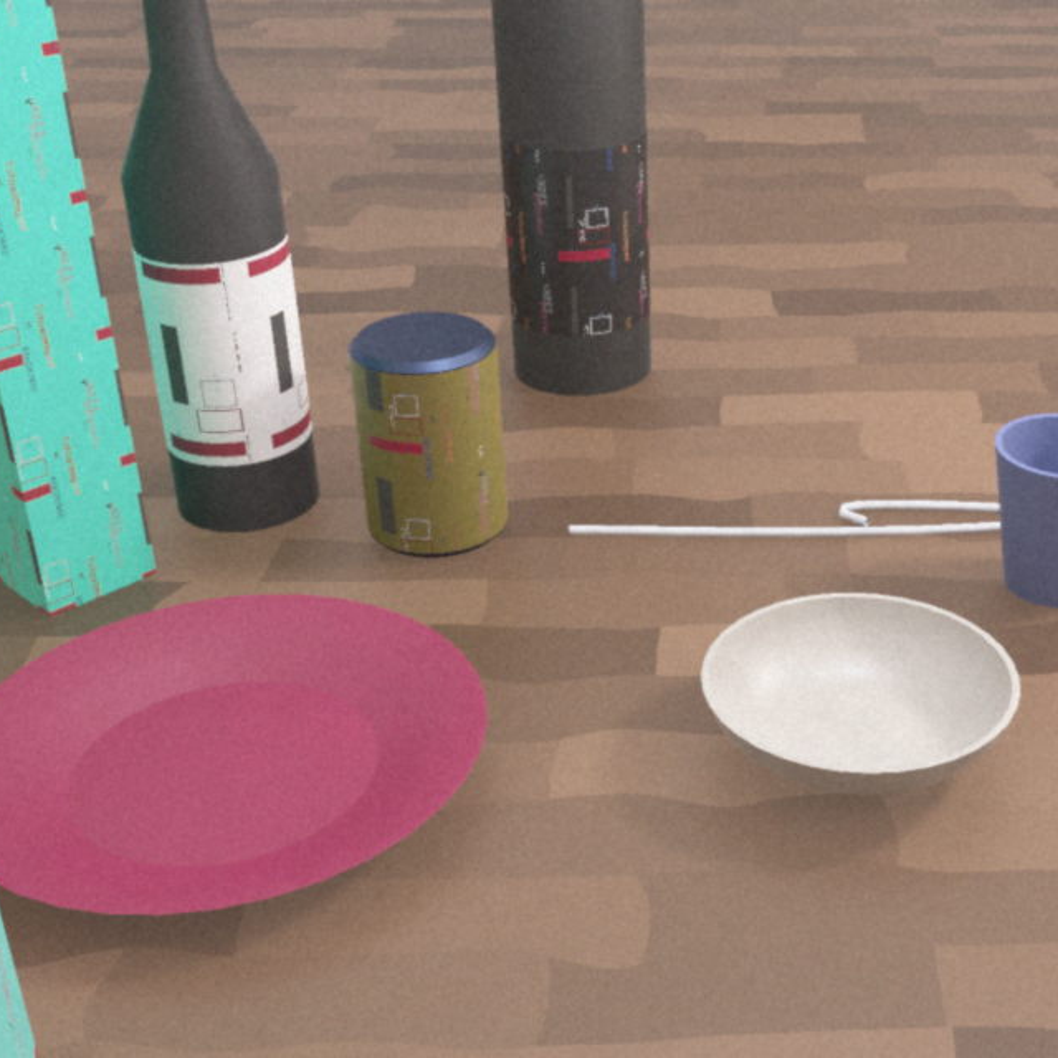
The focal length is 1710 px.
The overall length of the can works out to 12.5 cm.
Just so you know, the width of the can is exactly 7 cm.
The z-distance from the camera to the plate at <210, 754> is 72.2 cm.
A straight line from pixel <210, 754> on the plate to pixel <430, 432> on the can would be 19.6 cm long.
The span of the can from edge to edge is 7 cm.
